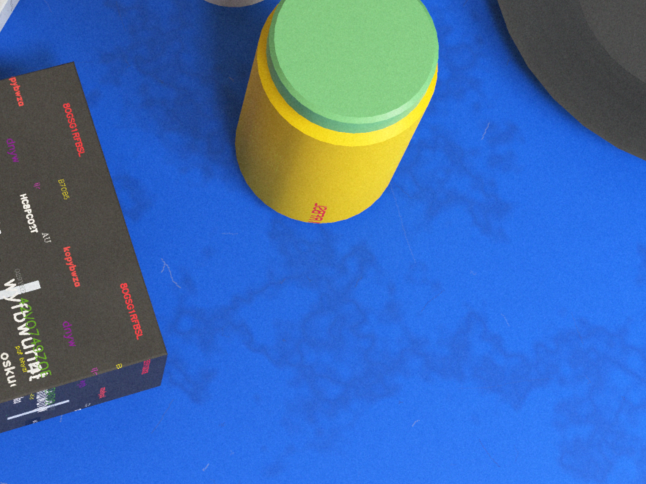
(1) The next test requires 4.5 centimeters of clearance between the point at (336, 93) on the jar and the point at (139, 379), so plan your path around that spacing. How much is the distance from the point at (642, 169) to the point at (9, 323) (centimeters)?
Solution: 32.4
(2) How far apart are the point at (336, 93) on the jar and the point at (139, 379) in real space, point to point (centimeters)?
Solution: 16
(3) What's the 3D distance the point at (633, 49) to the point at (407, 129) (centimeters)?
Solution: 19.1
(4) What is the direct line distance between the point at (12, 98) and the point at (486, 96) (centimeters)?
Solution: 23.8
